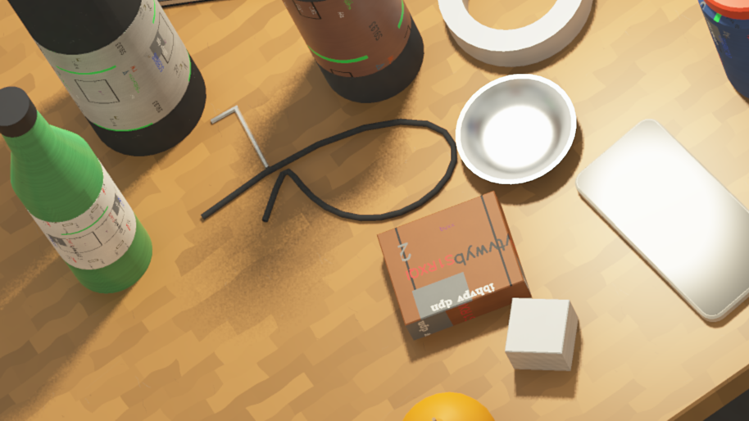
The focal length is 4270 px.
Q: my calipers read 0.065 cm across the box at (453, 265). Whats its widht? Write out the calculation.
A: 0.065 cm can't be right, so I'll go by the picture.
Distance from the camera ≈ 296.4 cm
Opposite edges: (393, 288), (513, 243)
Size in pixels = √((513 − 393)² + (288 − 243)²) = 128 px
Actual size = distance from the camera × size in pixels ÷ focal length = 296.4 × 128 ÷ 4270 = 8.9 cm
